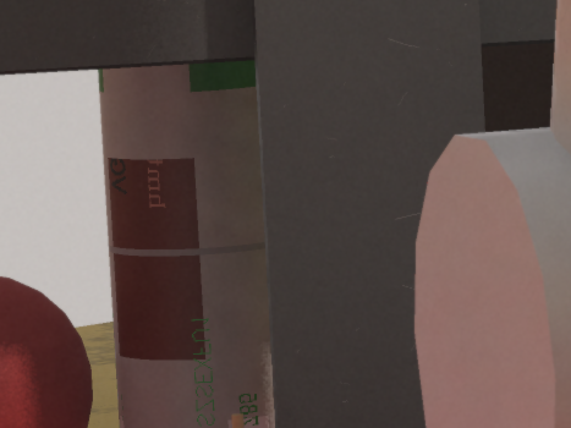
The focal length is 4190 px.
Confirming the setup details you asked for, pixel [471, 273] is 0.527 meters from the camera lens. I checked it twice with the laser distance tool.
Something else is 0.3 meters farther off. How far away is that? That comes to 0.827 meters.
